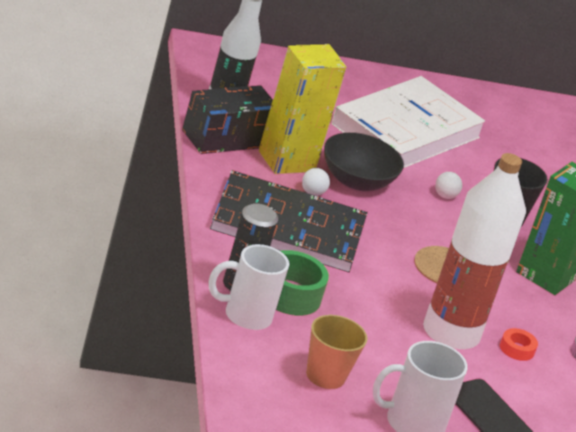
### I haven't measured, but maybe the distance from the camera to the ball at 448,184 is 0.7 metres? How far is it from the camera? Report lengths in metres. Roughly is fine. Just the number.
4.2

